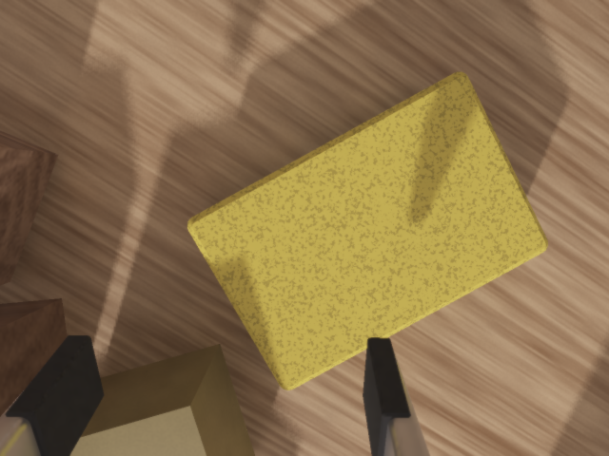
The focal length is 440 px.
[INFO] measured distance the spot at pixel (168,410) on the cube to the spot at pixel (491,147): 12.5 centimetres
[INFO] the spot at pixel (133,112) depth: 16.1 centimetres
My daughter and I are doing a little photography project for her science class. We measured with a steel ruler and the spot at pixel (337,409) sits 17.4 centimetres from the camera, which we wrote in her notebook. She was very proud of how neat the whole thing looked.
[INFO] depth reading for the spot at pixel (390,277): 14 centimetres
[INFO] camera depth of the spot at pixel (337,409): 17.4 centimetres
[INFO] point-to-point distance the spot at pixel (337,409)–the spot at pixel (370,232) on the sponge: 8 centimetres
